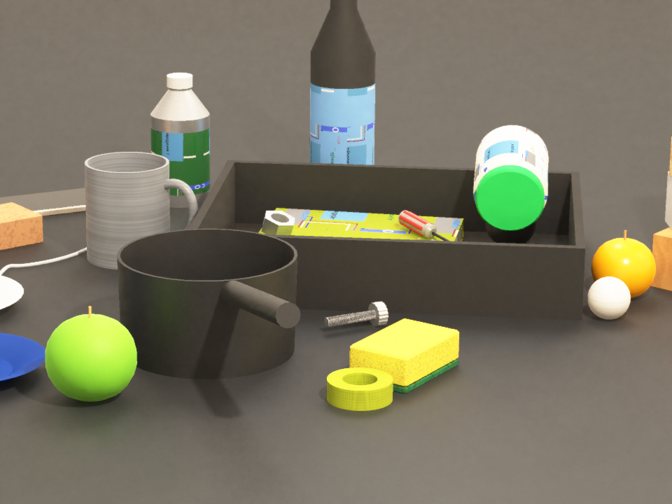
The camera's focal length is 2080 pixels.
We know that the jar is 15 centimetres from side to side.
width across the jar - 15 centimetres.
